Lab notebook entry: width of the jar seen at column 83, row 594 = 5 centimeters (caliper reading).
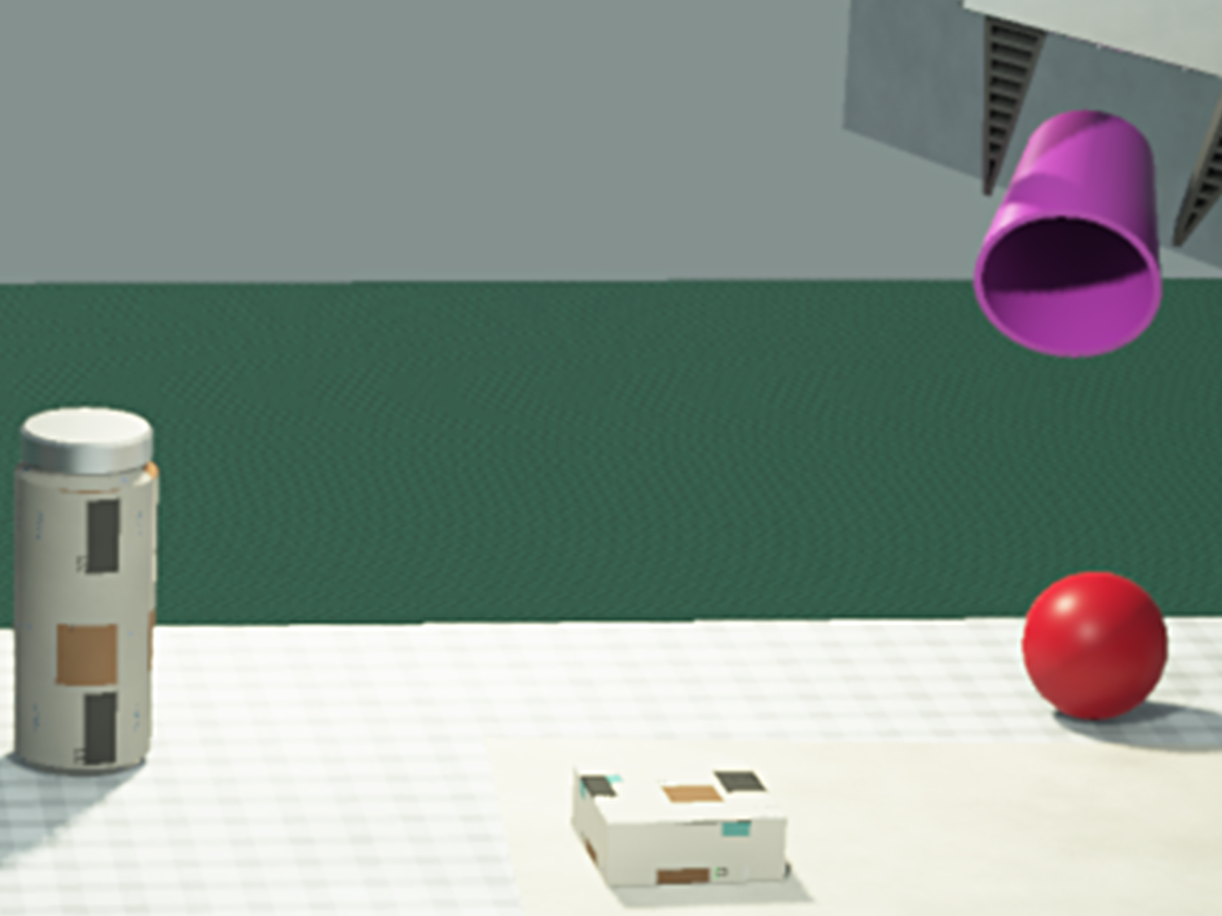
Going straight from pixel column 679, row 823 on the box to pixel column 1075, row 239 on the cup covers 24 centimeters.
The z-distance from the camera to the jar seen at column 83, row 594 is 196 centimeters.
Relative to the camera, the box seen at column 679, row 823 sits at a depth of 189 centimeters.
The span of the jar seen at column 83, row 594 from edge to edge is 5 centimeters.
